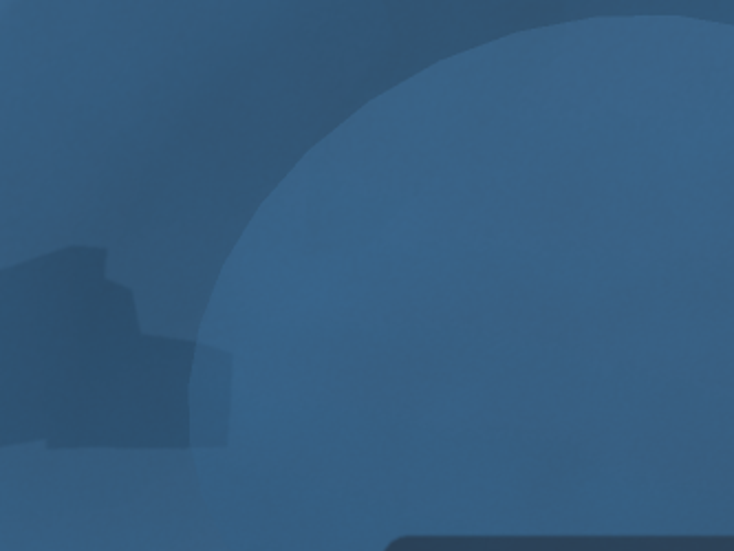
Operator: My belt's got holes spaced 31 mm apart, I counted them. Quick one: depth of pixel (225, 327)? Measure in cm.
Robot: That's 14.9 centimetres.
